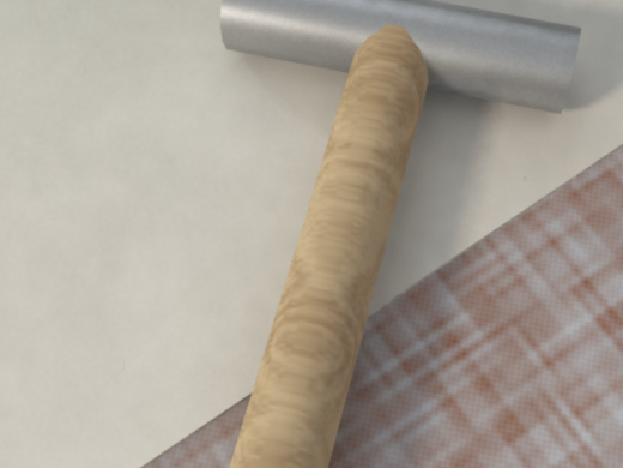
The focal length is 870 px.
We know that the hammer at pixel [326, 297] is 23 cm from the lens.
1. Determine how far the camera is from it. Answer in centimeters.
The depth is 23 cm.
